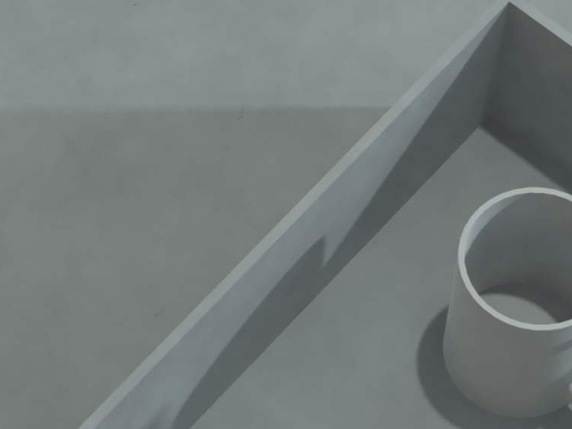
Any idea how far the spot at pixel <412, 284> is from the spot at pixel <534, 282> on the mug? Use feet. 0.2
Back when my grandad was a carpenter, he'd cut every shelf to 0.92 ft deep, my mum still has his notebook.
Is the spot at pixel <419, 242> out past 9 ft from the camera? no
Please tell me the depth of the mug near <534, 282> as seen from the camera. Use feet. 5.2
